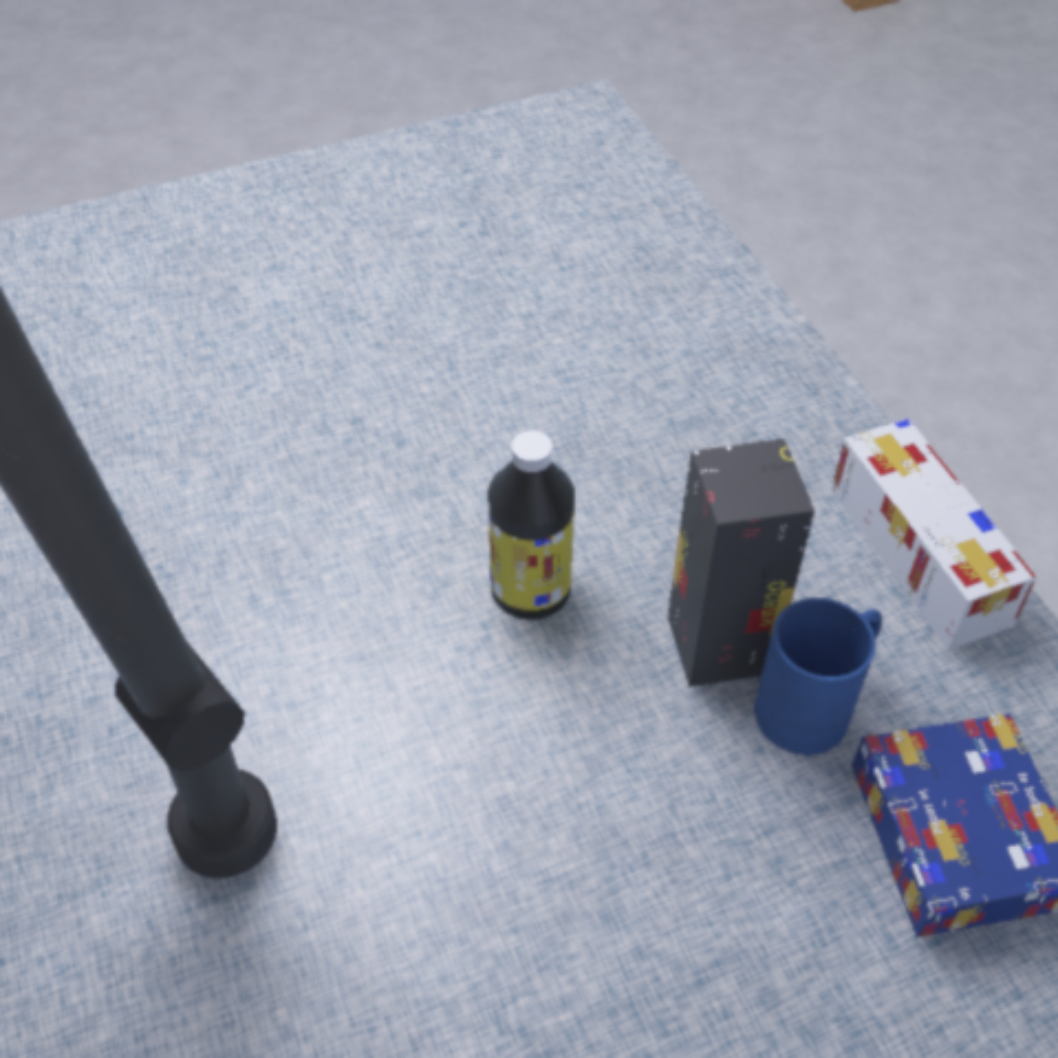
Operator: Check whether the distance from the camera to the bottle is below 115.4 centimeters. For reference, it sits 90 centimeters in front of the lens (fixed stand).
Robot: Yes
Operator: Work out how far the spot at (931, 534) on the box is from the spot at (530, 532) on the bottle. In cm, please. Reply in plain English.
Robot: The vector from the spot at (931, 534) on the box to the spot at (530, 532) on the bottle has a length of 29.2 centimeters.
